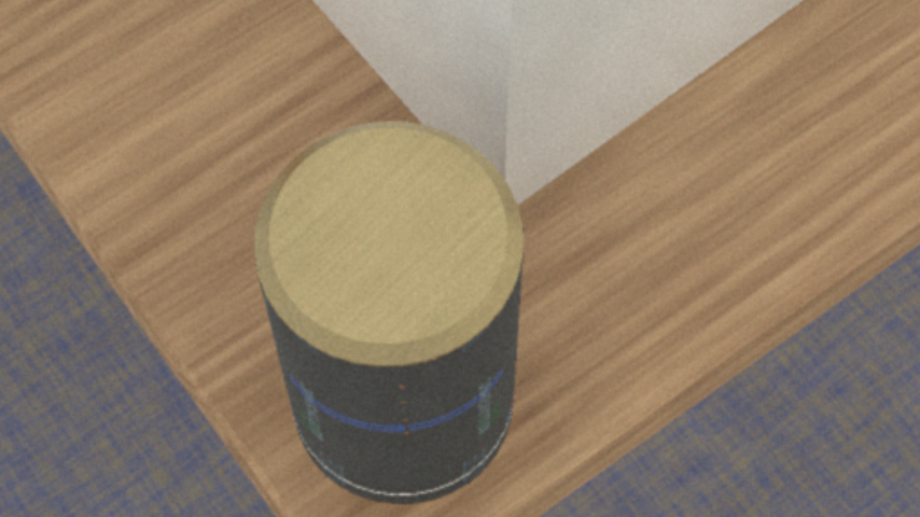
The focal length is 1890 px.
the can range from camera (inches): 17.8
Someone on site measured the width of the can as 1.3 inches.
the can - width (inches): 1.3
